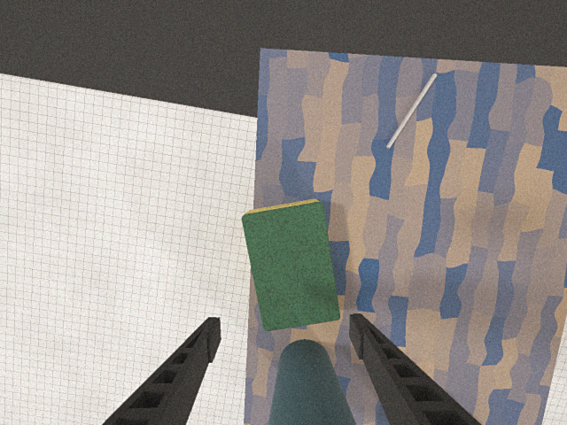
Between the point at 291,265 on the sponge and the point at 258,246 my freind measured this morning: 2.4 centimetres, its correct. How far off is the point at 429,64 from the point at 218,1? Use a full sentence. In the real scene, the point at 218,1 and the point at 429,64 are separated by 92.3 centimetres, point to point.
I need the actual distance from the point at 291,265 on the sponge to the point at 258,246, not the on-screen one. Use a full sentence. In the real scene, the point at 291,265 on the sponge and the point at 258,246 are separated by 2.4 centimetres, point to point.
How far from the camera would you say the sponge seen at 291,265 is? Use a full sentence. The scene depth at the sponge seen at 291,265 is 15.4 centimetres.
